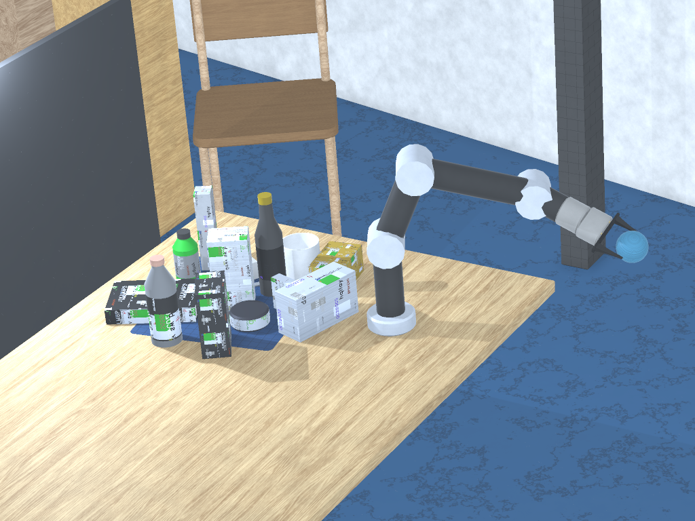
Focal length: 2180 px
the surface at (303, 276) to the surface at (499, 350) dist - 1.6 m
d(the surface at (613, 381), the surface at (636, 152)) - 1.2 m
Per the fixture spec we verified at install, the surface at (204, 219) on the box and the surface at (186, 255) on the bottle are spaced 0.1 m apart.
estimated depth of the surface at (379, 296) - 4.9 m
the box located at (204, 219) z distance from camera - 5.2 m
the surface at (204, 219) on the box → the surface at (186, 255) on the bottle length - 0.1 m
